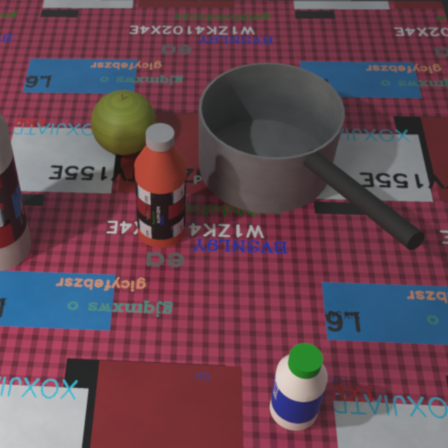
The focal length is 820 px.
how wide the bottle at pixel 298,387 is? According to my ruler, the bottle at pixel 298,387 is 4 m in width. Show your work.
4 m can't be right, so I'll go by the picture.
Distance ≈ 75.6 cm
Opposite edges: (274, 381), (323, 391)
Size in the image = √((323 - 274)² + (391 - 381)²) = 50 px
Actual size = distance × size in the image / focal length = 75.6 × 50 / 820 = 4.6 cm
